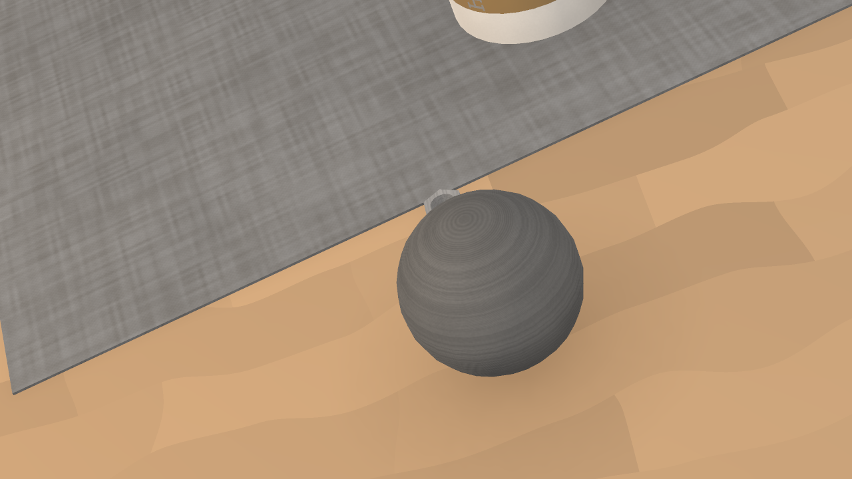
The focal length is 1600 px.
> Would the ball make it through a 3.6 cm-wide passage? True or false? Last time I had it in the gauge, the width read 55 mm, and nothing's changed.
false
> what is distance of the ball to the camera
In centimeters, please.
45.5
